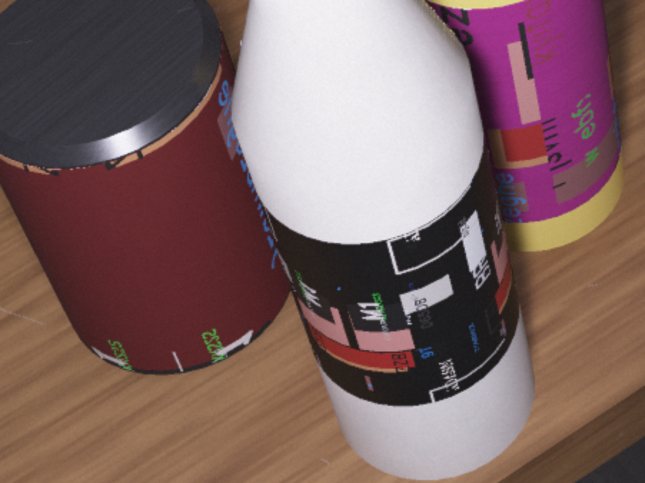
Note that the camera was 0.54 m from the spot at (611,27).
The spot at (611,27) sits 0.54 m from the camera.
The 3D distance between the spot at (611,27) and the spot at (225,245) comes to 0.133 m.
